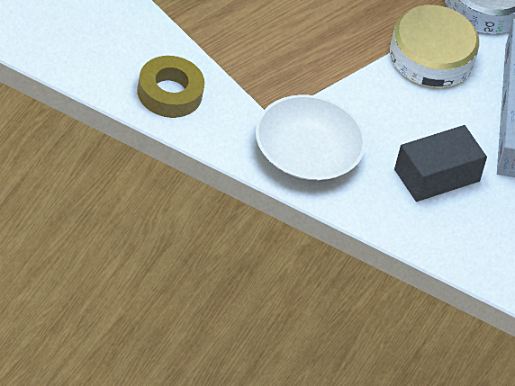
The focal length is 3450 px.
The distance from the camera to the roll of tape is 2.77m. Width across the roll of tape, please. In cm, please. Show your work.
Distance = 277.0 cm (as stated)
Edges: (139, 81), (203, 91)
Size in pixels = sqrt((203 - 139)^2 + (91 - 81)^2) = 65 px
Actual size = distance * size in pixels / focal length = 277.0 * 65 / 3450 = 5.2 cm
